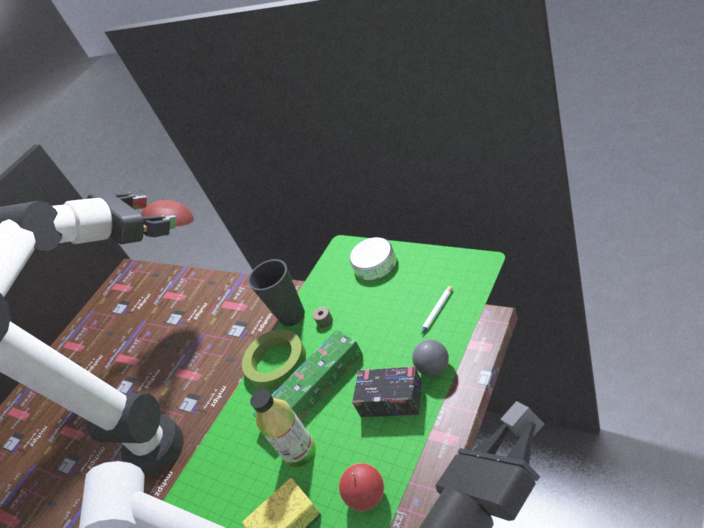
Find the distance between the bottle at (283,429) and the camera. That's 35.4 inches.
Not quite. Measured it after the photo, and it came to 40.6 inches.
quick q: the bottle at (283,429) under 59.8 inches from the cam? Yes
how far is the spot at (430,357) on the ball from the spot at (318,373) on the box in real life It comes to 8.5 inches.
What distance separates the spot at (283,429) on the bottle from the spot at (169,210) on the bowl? It comes to 20.4 inches.
